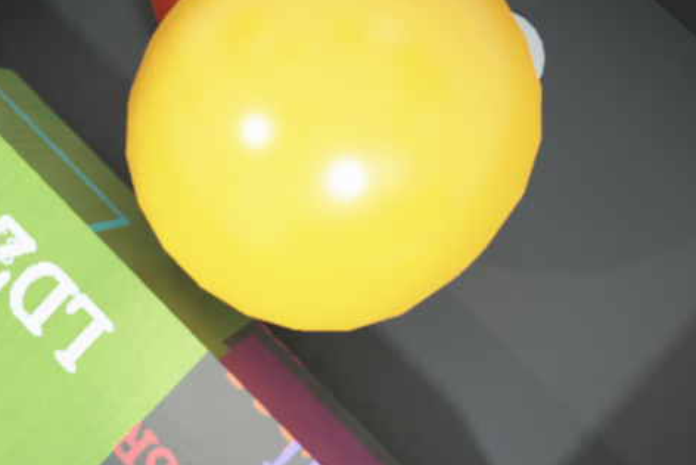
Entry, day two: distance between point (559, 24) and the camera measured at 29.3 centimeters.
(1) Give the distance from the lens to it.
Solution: 29.3 centimeters
